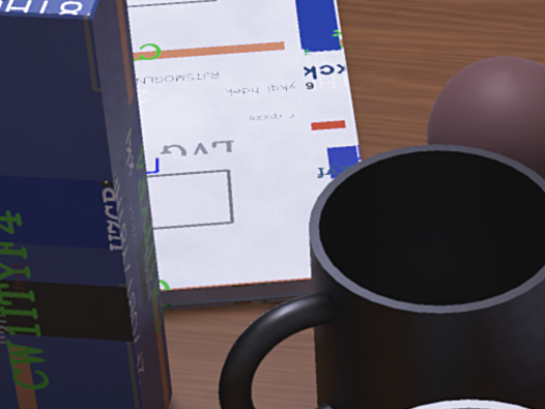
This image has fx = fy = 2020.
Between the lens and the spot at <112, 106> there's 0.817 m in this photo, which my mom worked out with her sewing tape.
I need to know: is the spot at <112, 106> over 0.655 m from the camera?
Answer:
Yes
